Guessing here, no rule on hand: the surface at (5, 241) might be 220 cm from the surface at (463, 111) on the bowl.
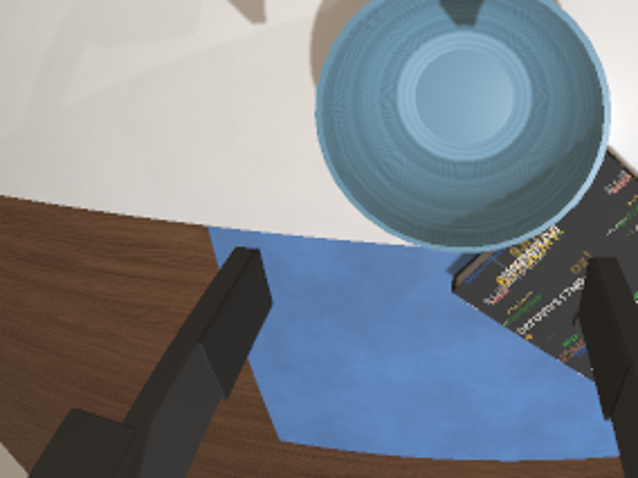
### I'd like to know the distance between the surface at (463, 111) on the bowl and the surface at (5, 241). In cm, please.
Around 238.4 cm

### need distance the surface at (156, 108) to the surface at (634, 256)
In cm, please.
Around 29.1 cm

